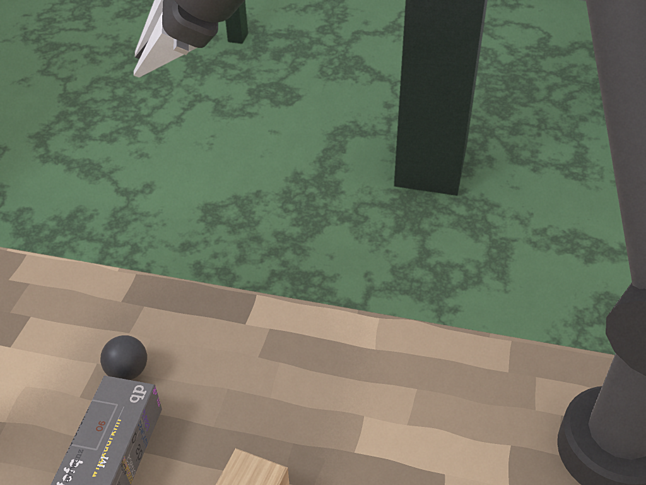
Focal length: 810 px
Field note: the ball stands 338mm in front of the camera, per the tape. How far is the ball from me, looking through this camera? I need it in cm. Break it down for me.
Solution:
Depth ~ 33.8 cm (as stated)
There's nothing to calculate: the depth is 33.8 cm.
